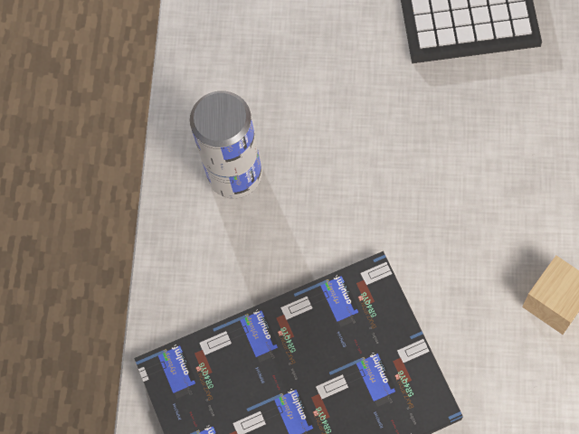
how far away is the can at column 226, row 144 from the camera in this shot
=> Somewhere near 40.7in.
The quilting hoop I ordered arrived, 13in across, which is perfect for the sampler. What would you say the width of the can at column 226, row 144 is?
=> 2in or so.
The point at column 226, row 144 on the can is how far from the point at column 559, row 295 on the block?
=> Looks like 12.7in.
